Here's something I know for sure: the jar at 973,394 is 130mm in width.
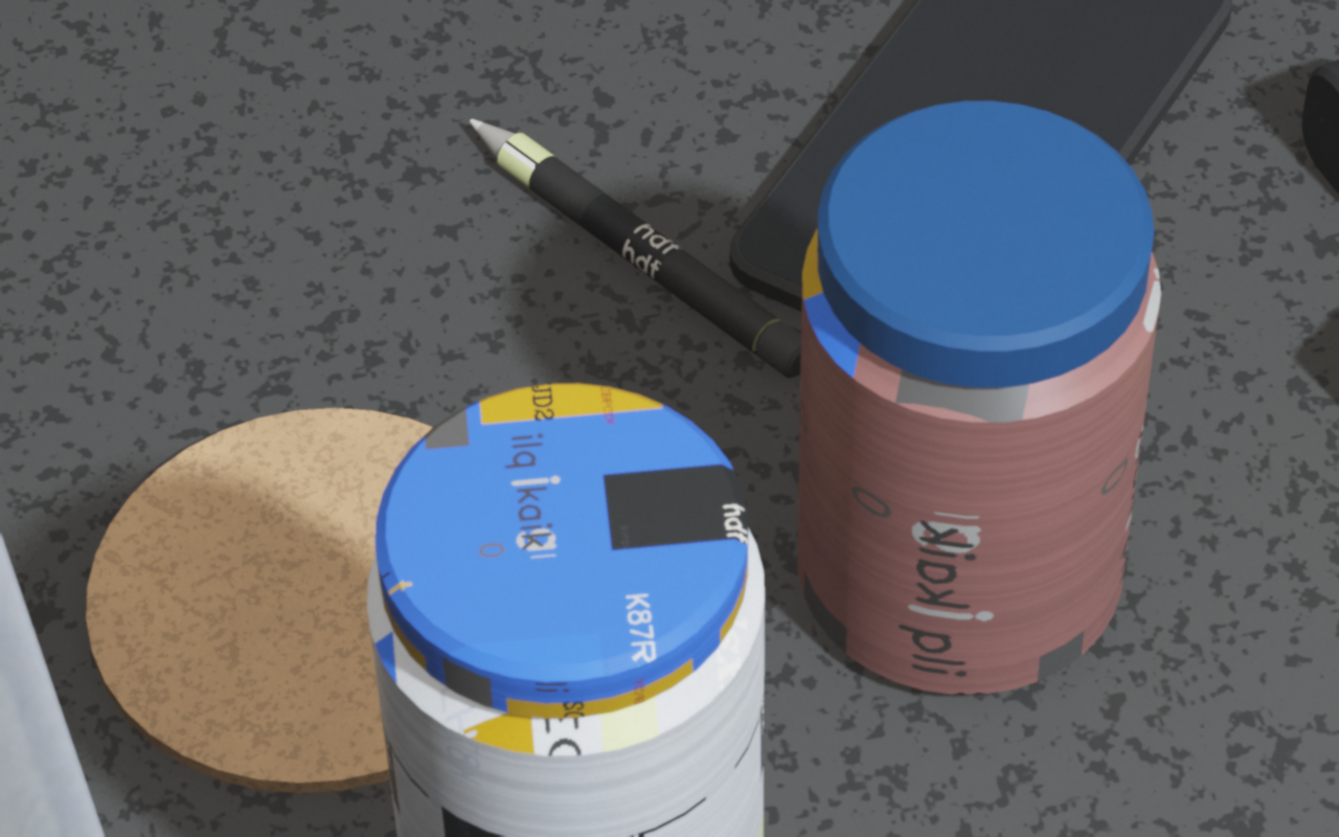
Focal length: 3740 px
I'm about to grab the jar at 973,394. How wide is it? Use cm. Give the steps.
Physical size ~ 13.0 cm, as given
Answer: 13.0 cm
